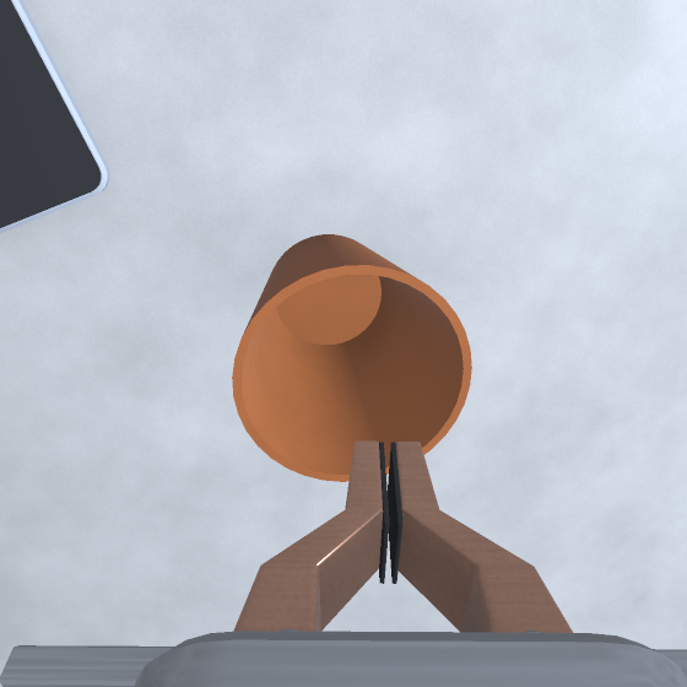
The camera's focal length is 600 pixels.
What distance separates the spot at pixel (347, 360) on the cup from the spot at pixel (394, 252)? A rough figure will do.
My estimate is 0.06 m.
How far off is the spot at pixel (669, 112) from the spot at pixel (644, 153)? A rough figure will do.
Around 0.02 m.
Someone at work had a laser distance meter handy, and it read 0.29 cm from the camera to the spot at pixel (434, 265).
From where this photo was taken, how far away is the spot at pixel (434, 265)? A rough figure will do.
About 0.29 m, going by the photo. Is 0.29 cm a typo?
